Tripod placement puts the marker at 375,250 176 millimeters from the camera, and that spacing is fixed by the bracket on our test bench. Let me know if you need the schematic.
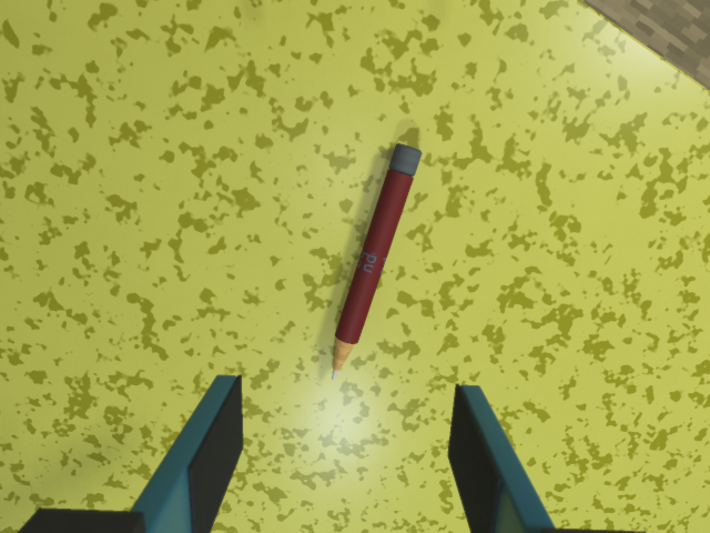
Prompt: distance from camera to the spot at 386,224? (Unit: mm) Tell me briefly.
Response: Depth: 173 millimeters.

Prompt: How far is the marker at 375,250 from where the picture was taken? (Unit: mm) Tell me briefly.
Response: Depth: 176 millimeters.

